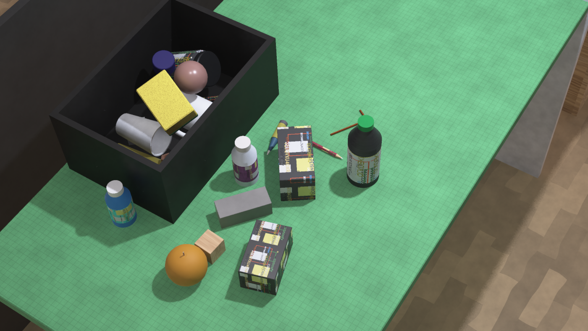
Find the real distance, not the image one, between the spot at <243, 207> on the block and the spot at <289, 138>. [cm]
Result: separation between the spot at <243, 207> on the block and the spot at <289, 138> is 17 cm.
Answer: 17 cm
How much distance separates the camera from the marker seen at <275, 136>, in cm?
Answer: 190 cm
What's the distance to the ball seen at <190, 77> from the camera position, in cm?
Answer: 182 cm
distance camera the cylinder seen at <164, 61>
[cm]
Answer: 189 cm
